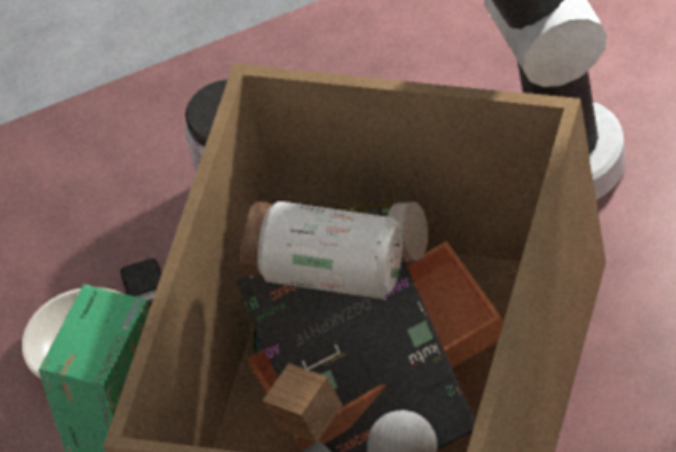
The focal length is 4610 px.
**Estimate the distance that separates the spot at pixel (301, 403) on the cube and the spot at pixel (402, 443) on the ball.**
0.09 metres

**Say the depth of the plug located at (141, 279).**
4.02 metres

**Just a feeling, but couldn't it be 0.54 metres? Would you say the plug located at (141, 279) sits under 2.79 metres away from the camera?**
no

